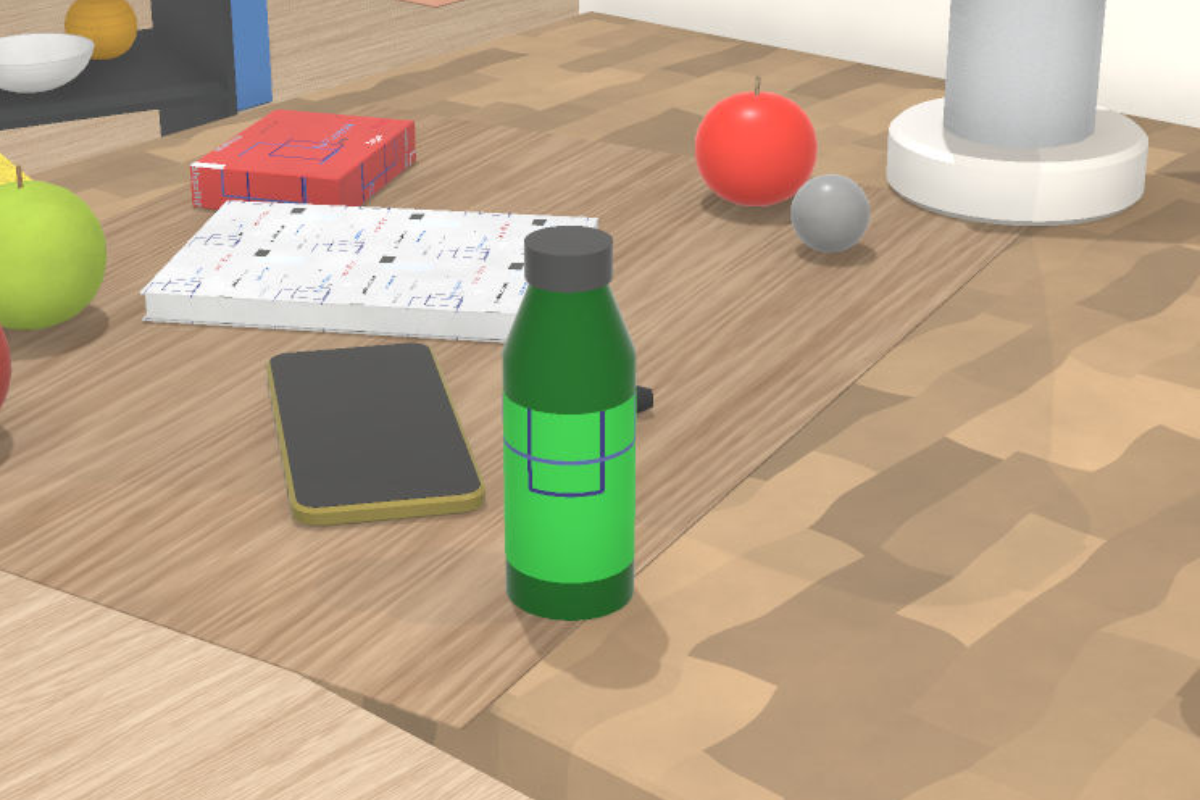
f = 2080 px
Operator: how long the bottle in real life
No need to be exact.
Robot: 14 centimeters
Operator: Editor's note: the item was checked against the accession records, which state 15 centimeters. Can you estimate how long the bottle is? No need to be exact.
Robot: 15 centimeters
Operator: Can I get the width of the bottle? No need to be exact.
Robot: 5 centimeters
